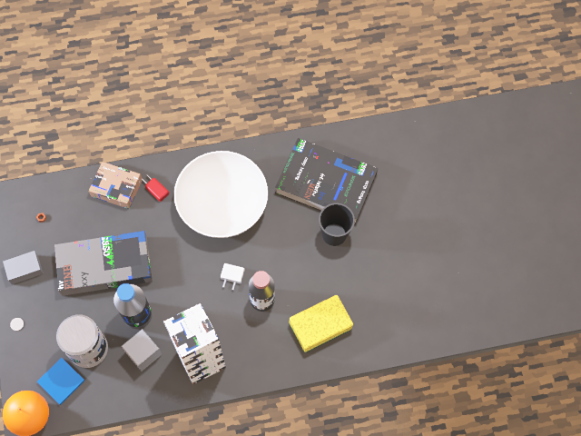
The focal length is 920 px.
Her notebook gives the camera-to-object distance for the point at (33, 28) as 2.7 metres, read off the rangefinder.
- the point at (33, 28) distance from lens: 2.7 metres
